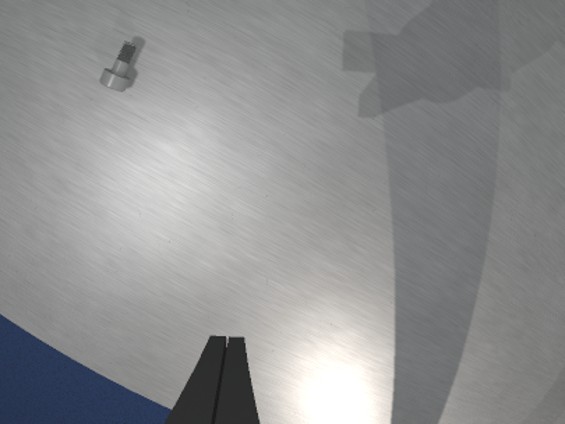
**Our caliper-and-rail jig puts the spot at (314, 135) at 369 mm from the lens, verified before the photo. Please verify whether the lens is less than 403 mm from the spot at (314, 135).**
Yes.

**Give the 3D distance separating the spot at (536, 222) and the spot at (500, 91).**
162 mm.

